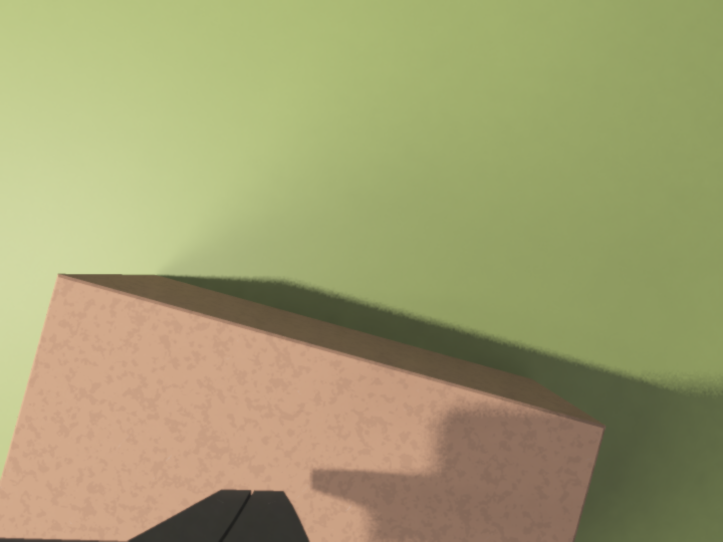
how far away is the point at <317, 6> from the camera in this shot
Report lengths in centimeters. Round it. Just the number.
28
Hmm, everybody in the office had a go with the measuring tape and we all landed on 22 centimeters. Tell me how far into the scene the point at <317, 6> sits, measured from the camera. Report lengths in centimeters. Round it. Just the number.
22
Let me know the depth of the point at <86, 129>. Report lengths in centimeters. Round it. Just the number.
22
